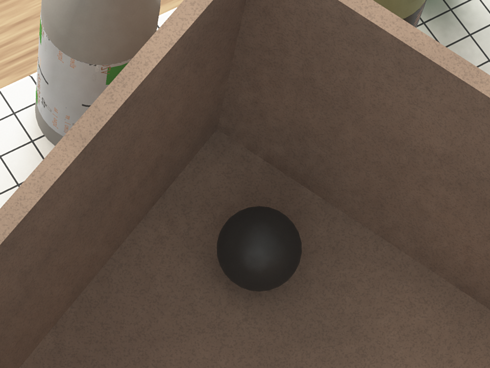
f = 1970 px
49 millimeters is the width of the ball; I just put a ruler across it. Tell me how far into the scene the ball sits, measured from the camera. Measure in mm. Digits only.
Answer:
1131
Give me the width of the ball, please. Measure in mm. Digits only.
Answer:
49
